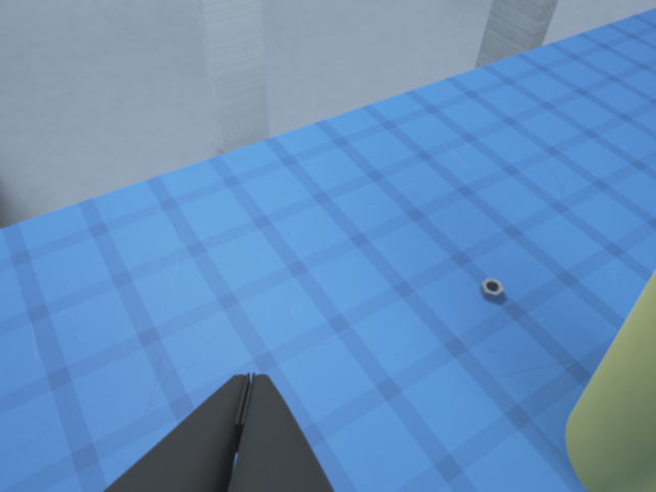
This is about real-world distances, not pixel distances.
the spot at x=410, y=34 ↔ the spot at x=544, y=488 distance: 2.301 meters
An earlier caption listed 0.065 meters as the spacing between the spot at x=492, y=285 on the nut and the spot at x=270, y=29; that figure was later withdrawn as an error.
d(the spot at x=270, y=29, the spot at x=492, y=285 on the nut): 2.213 meters
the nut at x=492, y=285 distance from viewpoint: 0.255 meters
